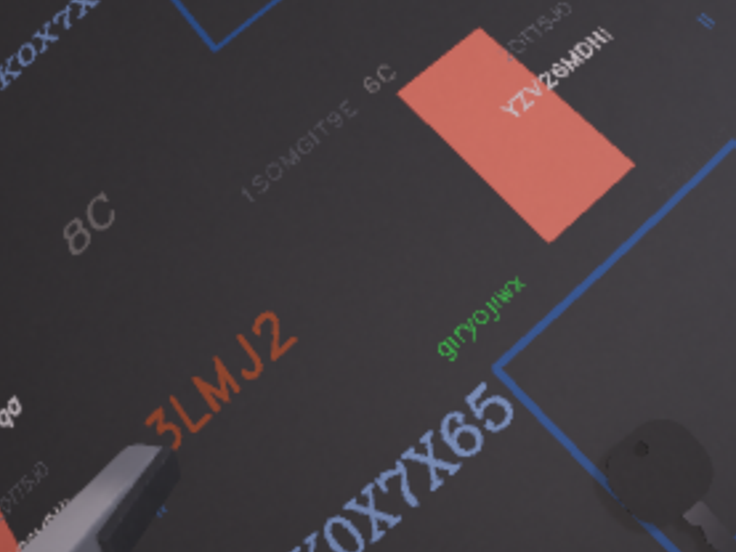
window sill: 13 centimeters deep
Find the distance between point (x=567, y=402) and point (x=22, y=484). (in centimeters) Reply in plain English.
Somewhere around 17.5 centimeters.
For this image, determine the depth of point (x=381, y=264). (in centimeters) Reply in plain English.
Looks like 21.2 centimeters.
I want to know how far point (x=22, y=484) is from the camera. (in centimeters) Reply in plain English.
Looks like 22.4 centimeters.
